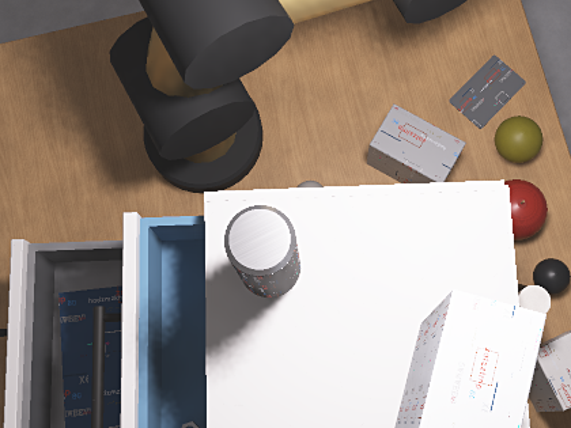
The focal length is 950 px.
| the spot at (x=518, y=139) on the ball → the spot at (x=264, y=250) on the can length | 0.517 m |
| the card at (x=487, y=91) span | 0.084 m |
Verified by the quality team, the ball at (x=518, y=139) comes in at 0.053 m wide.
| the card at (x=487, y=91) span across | 0.052 m |
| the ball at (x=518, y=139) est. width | 0.053 m |
